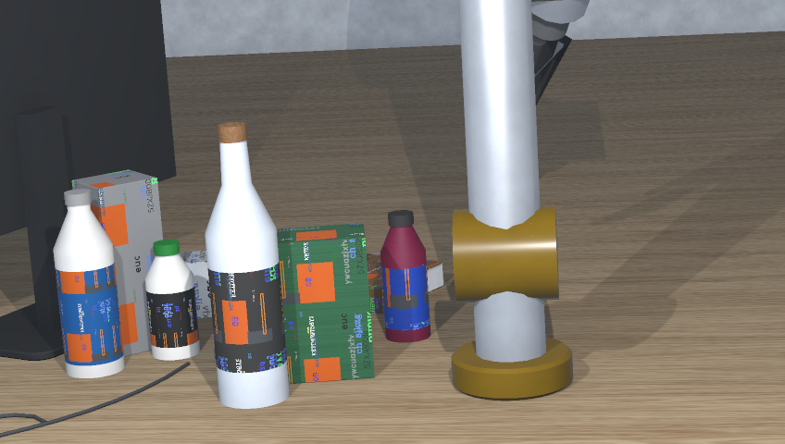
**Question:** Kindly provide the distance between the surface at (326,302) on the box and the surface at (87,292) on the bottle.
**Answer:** approximately 0.28 m

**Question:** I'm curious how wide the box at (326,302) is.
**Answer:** approximately 0.09 m

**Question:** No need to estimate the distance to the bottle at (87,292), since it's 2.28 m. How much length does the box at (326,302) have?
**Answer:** approximately 0.19 m

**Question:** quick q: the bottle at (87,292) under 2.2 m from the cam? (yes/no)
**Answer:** no

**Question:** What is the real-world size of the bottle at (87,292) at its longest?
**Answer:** approximately 0.23 m

